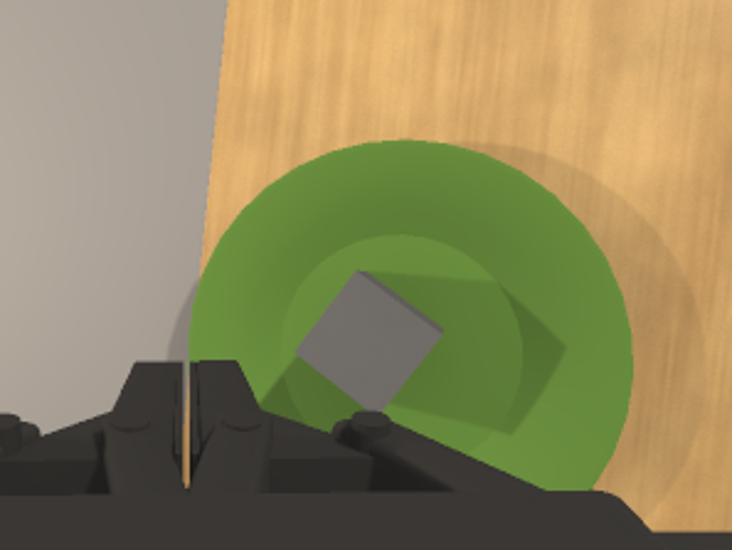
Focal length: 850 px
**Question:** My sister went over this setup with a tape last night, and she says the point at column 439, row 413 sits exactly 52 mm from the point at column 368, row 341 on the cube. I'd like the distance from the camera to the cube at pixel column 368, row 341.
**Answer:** 298 mm from the camera.

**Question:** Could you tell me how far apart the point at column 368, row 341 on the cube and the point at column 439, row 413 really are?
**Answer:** I'll go with the given 52 mm.

